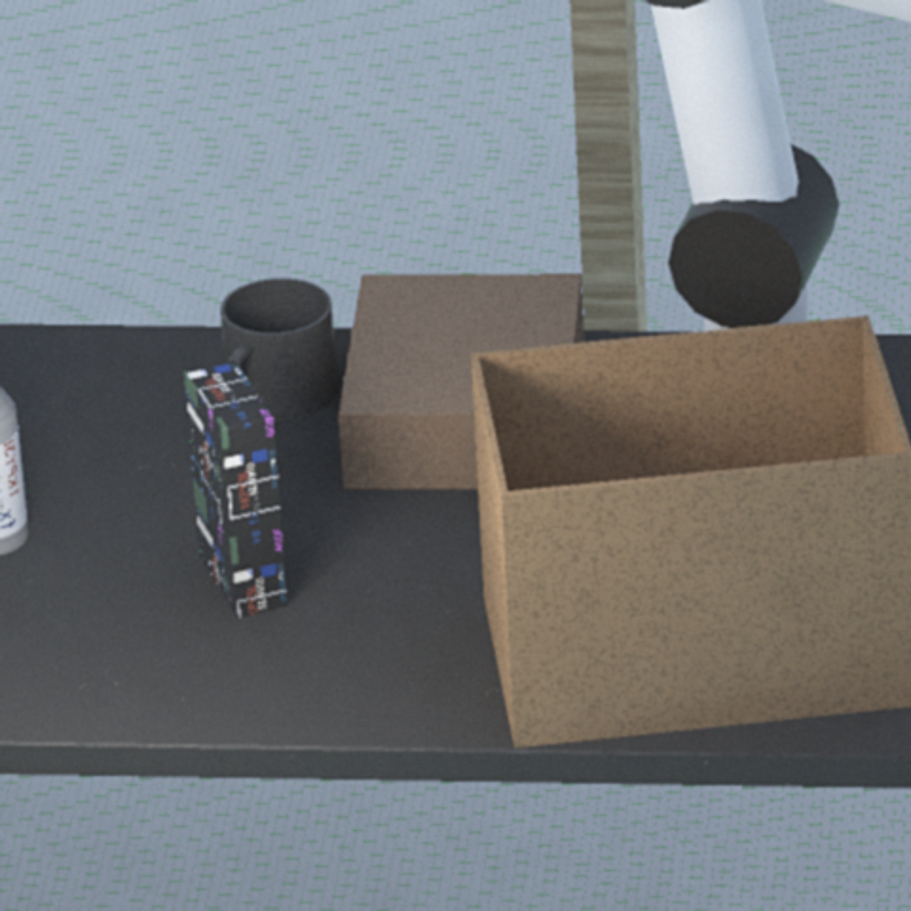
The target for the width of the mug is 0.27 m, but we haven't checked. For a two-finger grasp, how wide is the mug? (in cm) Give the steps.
Distance from the camera ≈ 486.7 cm
Edge pixels: (223, 354), (333, 344)
Apparent size = sqrt((333 - 223)^2 + (354 - 344)^2) = 110 px
Focal length ≈ 6120 px
Actual size = distance from the camera * apparent size / focal length = 486.7 * 110 / 6120 = 8.7 cm
